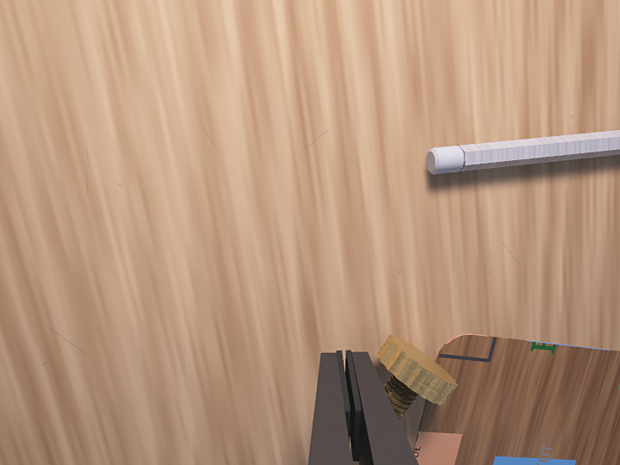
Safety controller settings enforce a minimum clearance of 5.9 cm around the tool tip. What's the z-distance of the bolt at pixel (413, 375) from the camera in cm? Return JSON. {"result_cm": 13.6}
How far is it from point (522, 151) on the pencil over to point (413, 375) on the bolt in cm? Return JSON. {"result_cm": 9}
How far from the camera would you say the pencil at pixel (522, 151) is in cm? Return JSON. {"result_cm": 14.6}
